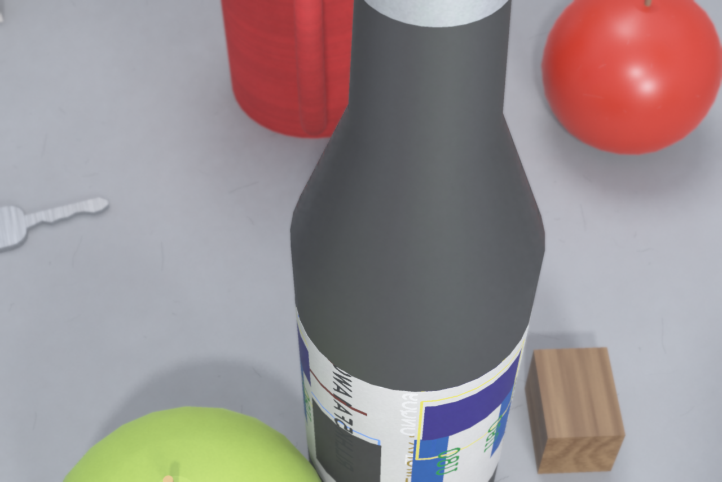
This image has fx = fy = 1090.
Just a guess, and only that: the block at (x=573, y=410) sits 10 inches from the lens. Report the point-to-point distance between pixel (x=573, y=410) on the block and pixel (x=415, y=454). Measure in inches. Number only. 3.5
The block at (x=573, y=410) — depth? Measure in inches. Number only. 14
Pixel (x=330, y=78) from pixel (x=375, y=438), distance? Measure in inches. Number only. 7.7
